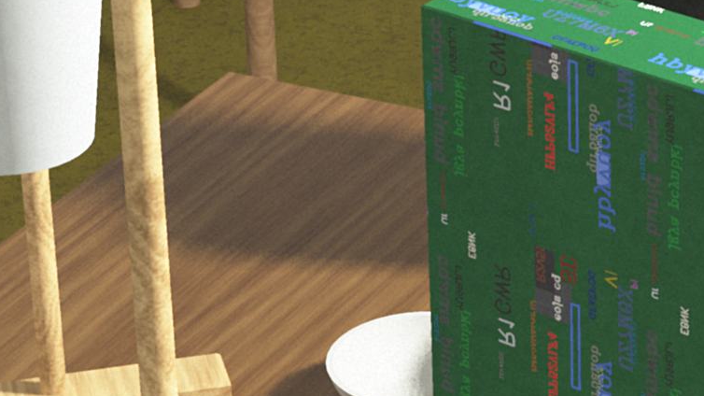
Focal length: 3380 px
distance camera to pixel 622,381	1.29m
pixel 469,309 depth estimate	1.33m
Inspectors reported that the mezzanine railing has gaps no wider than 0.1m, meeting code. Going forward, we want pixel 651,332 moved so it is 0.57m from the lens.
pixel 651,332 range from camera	1.27m
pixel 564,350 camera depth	1.3m
